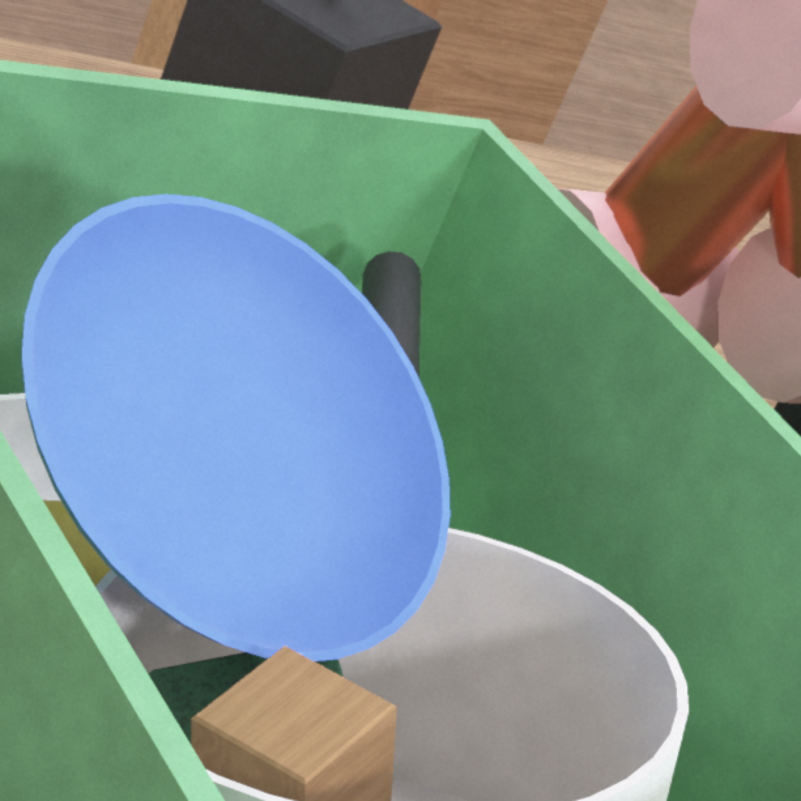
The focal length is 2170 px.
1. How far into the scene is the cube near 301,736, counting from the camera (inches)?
22 inches.
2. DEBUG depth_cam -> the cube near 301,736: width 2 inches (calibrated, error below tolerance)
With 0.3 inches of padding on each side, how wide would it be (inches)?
2.6 inches.
